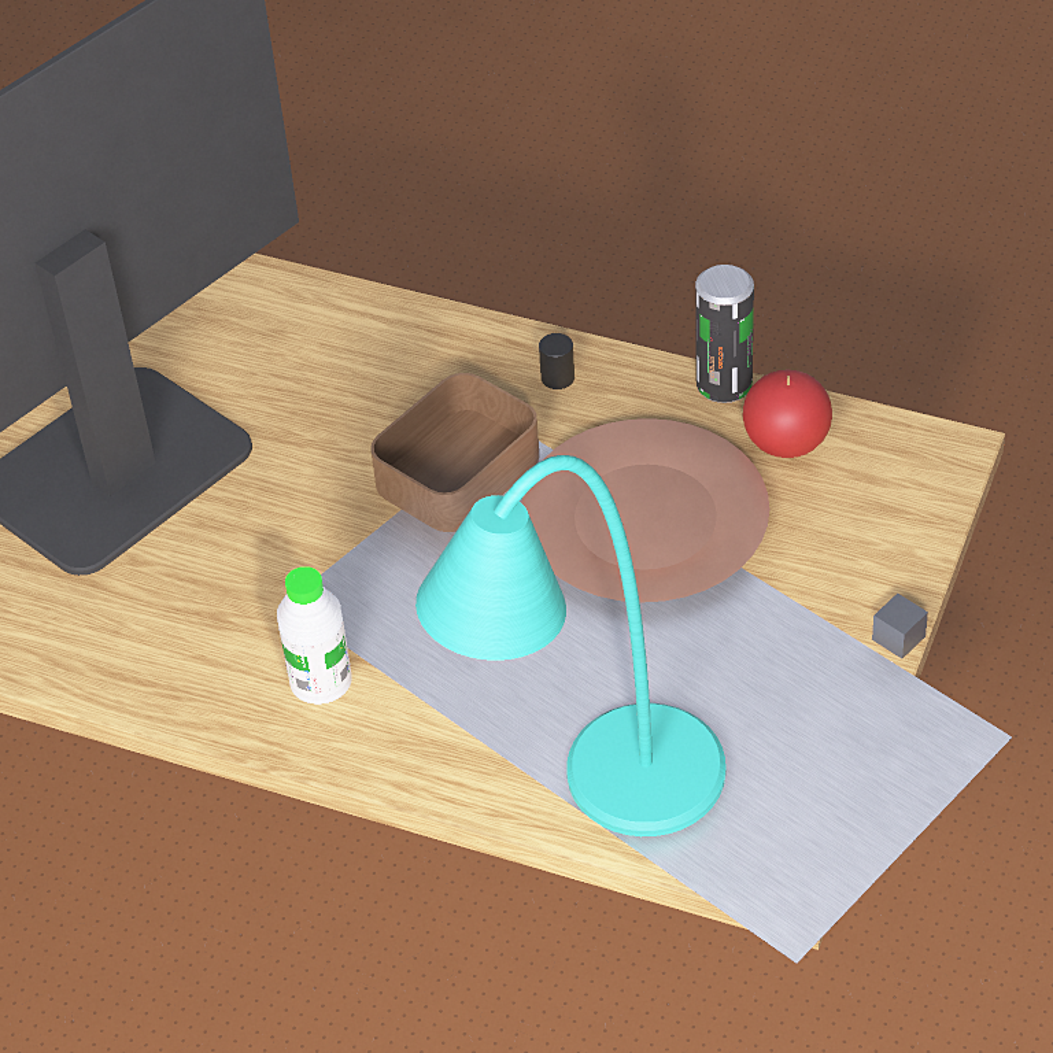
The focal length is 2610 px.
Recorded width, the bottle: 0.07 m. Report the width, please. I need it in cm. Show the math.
Actual span = 7.0 cm (given)
Answer: 7.0 cm
